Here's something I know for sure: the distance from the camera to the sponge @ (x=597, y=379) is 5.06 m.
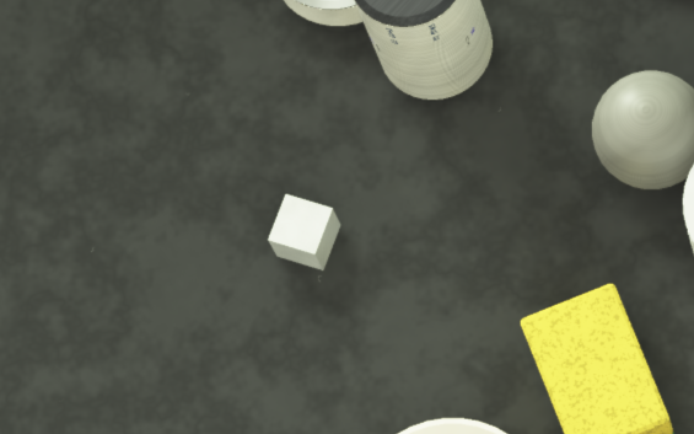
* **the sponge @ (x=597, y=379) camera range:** 5.06 m
